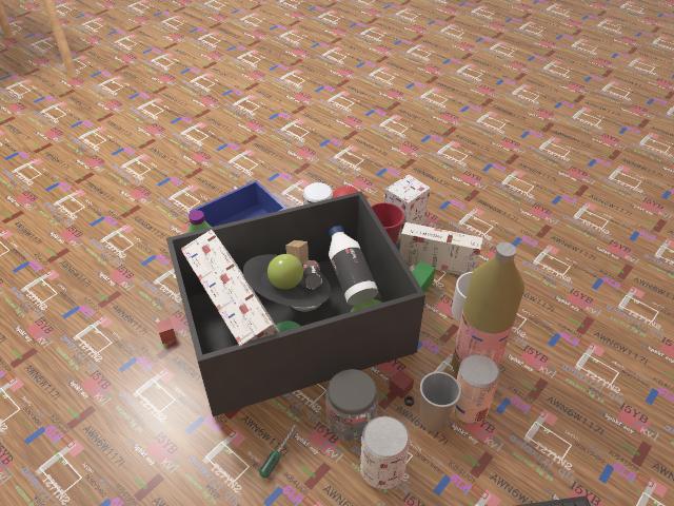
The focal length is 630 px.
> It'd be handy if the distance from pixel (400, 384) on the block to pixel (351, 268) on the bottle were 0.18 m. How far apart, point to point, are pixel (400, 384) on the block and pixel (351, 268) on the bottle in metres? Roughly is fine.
0.23 m
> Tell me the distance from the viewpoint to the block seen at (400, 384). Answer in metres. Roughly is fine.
1.13 m
